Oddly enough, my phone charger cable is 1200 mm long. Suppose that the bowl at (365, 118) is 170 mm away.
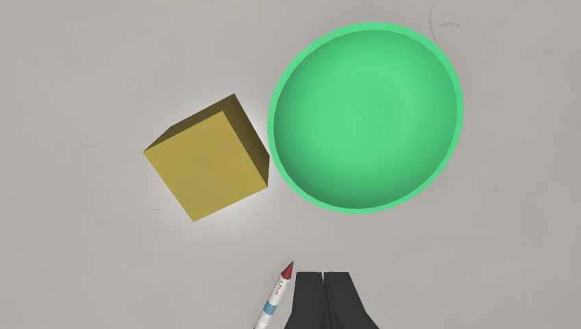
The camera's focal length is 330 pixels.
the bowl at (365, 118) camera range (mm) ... 170
